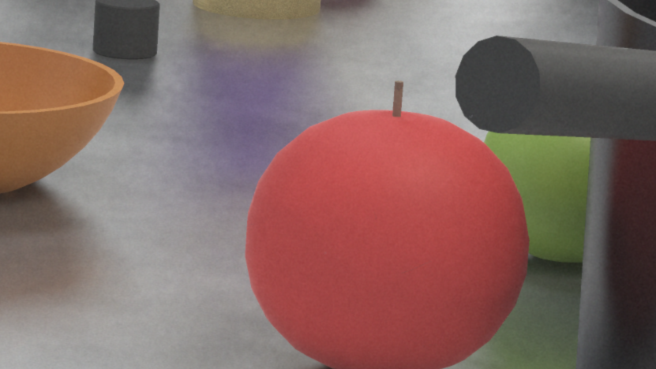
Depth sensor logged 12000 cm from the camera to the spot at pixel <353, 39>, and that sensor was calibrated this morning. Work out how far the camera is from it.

I think there's been a mix-up: it looks like 149.3 cm, not 12000 cm.

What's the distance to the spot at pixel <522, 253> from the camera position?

102.3 cm

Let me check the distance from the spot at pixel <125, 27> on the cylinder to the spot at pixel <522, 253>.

42.9 cm

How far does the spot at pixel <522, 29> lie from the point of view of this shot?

153.7 cm

